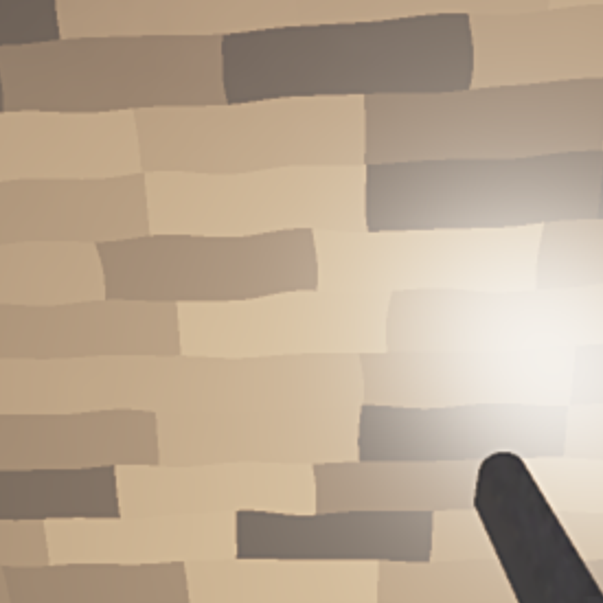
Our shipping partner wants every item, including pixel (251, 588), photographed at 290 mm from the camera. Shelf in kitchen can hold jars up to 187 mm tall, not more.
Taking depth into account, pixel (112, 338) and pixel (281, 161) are 88 mm apart.
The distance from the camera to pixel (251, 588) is 309 mm.
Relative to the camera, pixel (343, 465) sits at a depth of 289 mm.
